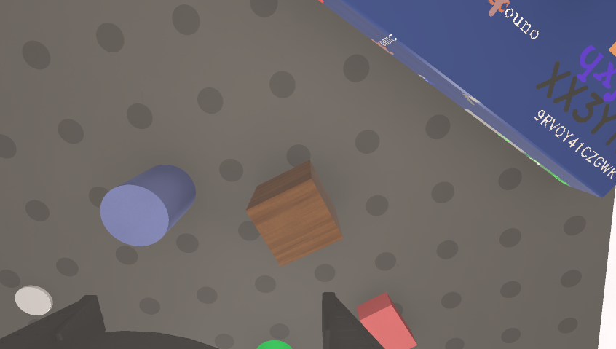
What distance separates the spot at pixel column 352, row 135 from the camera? About 154 mm
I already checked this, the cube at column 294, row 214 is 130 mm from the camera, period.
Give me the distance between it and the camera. 130 mm
